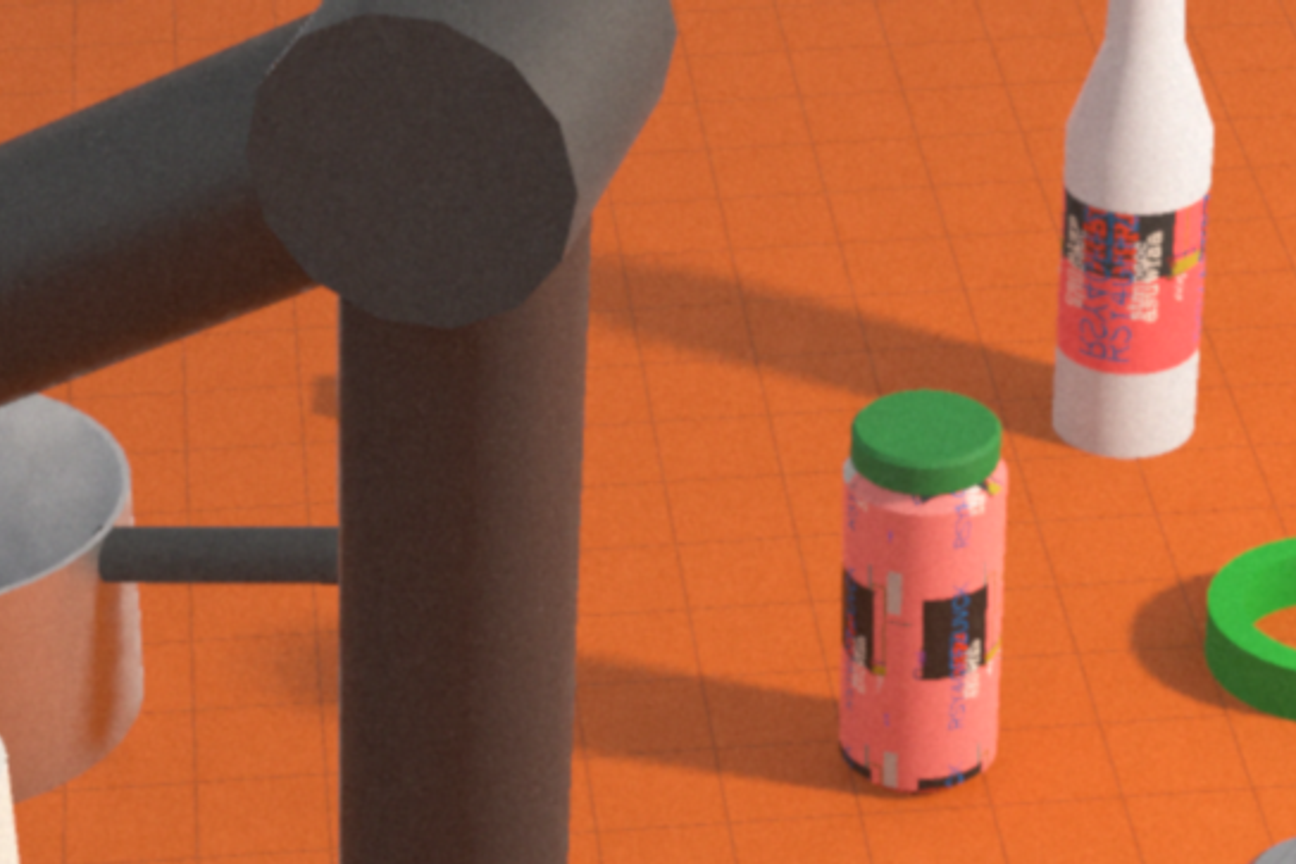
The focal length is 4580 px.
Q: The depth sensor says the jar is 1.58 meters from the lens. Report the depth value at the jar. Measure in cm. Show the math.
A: Depth = 158.0 cm (given)
No estimate is needed, so the answer is 158.0 cm.
